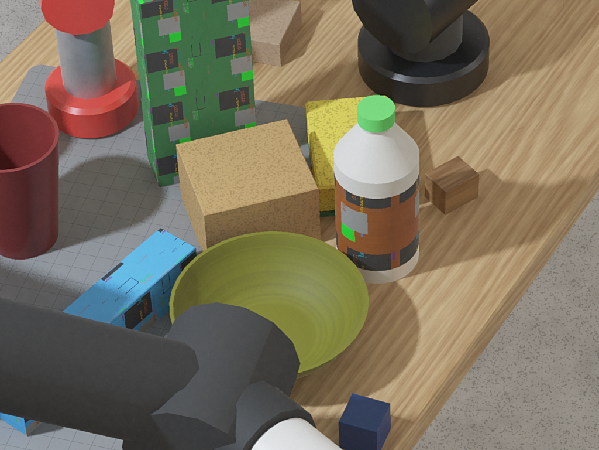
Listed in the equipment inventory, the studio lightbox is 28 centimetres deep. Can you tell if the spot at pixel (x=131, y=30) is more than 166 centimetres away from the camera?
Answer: Yes
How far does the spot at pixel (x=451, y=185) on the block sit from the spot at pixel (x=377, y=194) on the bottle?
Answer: 13 centimetres
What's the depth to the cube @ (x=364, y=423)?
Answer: 171 centimetres
